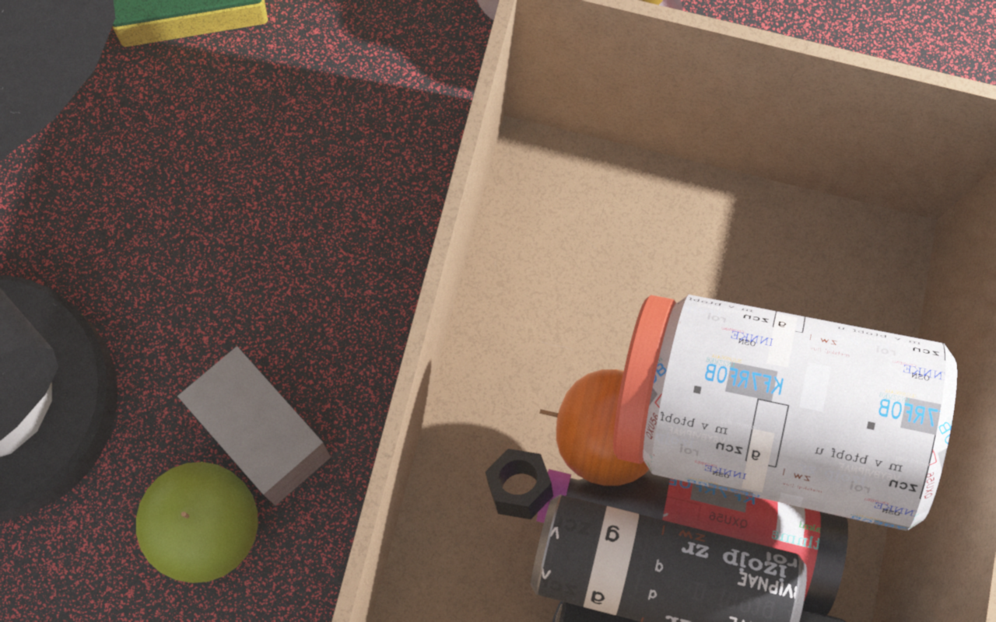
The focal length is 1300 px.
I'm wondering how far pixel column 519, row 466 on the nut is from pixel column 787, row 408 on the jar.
18.2 cm
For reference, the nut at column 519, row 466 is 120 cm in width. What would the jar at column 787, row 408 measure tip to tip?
14.6 cm
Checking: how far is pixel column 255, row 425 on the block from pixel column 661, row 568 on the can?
24 cm
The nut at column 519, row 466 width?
About 3.2 cm, going by the photo. Is 120 cm a typo?
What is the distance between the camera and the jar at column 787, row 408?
58.4 cm
